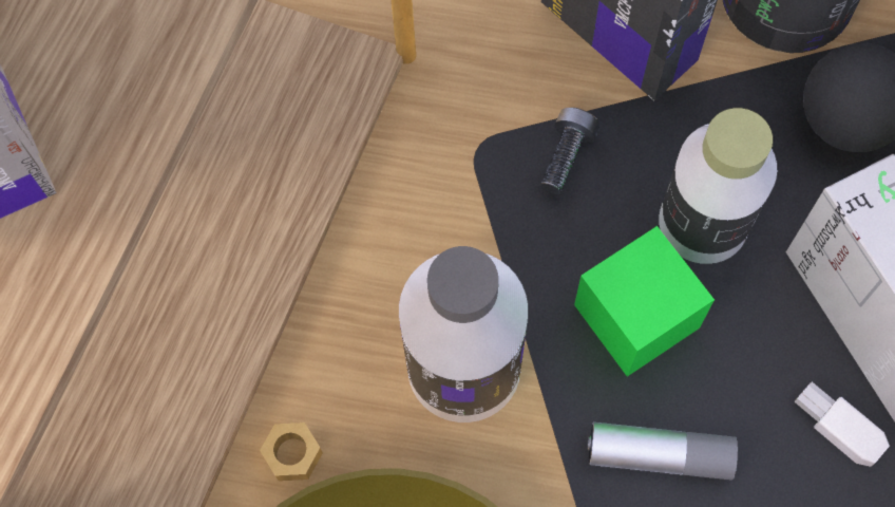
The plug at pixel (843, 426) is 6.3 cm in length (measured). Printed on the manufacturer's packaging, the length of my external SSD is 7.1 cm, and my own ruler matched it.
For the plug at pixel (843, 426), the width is 2.7 cm.
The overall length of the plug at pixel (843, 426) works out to 6.3 cm.
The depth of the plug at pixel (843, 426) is 92.2 cm.
